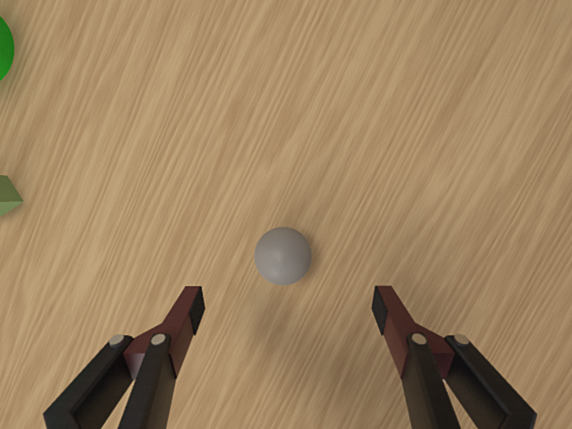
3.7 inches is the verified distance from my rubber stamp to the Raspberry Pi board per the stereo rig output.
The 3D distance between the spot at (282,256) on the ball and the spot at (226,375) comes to 4.8 inches.
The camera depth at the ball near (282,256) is 6.8 inches.
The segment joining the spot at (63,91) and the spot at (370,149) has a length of 9.3 inches.
